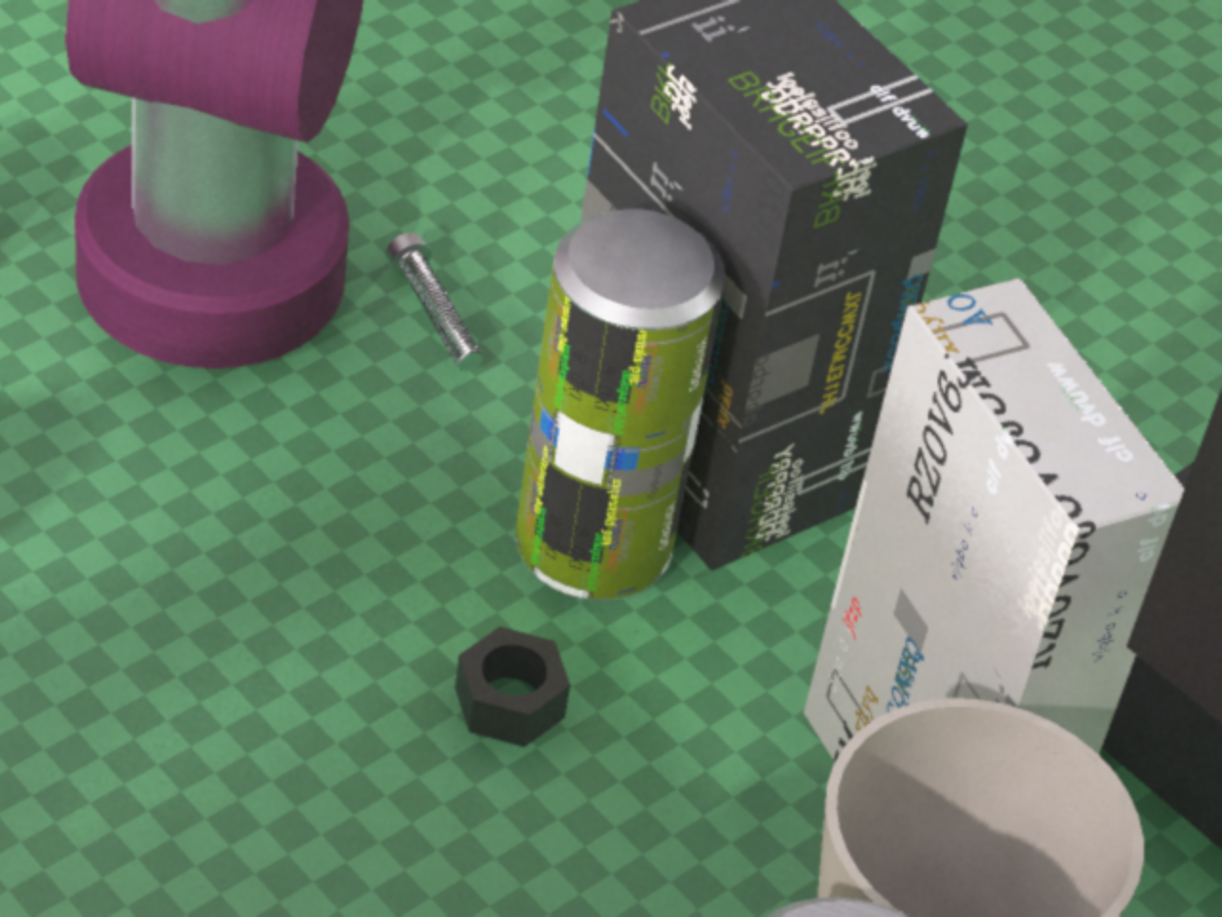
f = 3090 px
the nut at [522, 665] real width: 3.6 centimetres
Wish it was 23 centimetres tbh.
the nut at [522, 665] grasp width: 3.6 centimetres
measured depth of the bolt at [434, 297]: 110.9 centimetres
